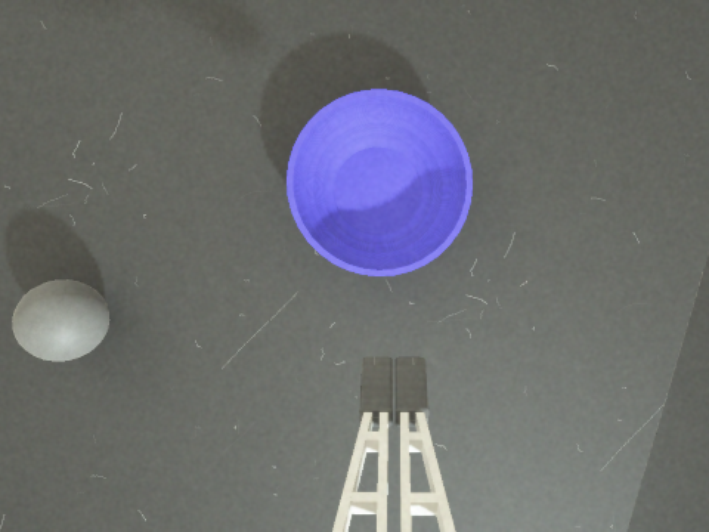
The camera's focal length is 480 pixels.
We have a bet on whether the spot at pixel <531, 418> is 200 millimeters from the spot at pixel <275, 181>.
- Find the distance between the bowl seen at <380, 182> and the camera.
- The z-distance from the camera to the bowl seen at <380, 182> is 261 millimeters.
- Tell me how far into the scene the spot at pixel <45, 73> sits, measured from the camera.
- In camera coordinates, the spot at pixel <45, 73> has a depth of 262 millimeters.
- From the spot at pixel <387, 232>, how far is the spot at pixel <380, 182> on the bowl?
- A straight line from the spot at pixel <380, 182> on the bowl to the spot at pixel <387, 232> would be 28 millimeters long.
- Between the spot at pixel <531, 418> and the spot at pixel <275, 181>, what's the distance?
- The vector from the spot at pixel <531, 418> to the spot at pixel <275, 181> has a length of 196 millimeters.
